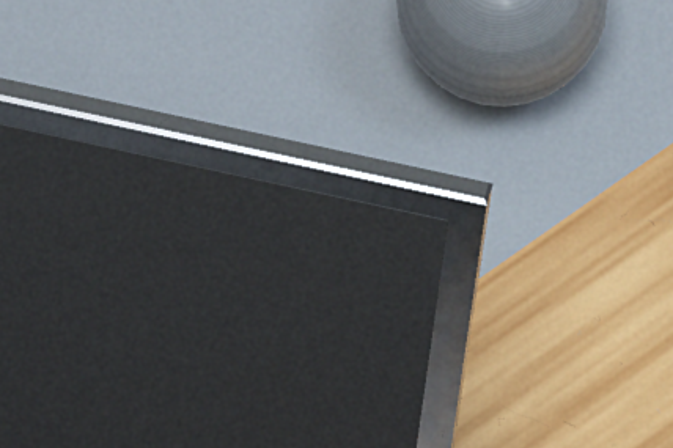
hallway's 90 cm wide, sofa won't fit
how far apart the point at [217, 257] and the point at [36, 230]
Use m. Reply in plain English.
roughly 0.05 m

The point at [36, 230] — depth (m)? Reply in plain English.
1.38 m.

